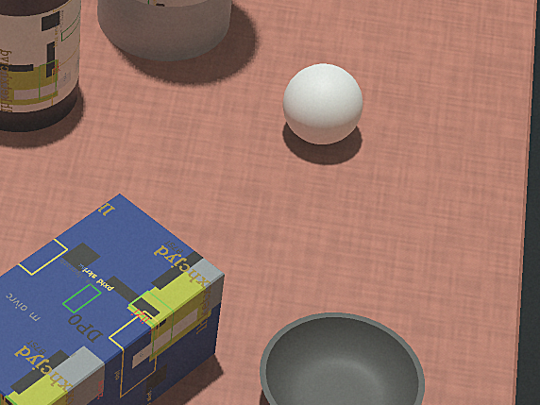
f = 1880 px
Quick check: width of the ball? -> Looks like 4.2 cm.
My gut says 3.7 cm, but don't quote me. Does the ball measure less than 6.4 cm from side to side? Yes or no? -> yes
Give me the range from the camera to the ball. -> Roughly 98.5 cm from the viewpoint.
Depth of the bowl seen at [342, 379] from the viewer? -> Depth: 91.1 cm.
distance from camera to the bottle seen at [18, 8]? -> The depth is 94.1 cm.
